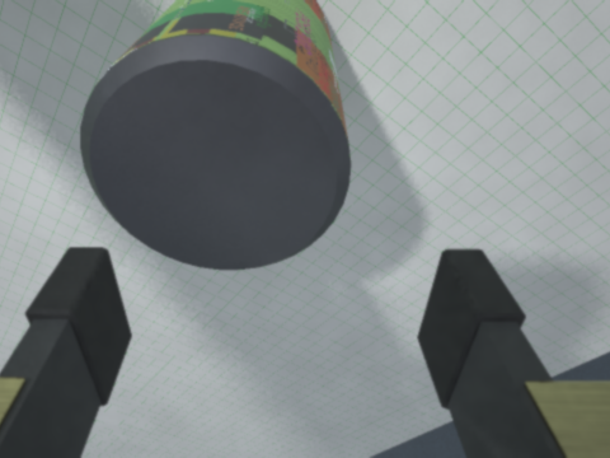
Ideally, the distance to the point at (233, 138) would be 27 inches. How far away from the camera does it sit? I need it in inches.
Measured from the camera, the point at (233, 138) is 4.1 inches away.

